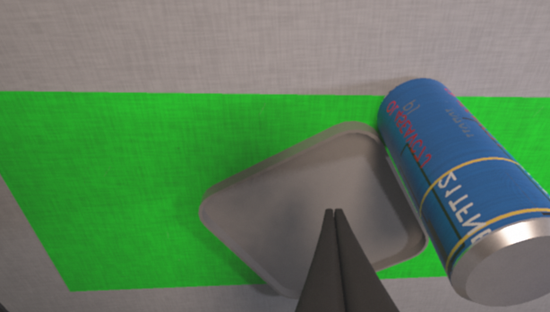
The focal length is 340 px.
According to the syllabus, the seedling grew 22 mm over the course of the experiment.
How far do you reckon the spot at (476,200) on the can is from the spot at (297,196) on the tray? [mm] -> 161
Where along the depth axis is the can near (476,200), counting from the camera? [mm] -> 130
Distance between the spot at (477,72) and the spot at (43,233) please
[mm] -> 357
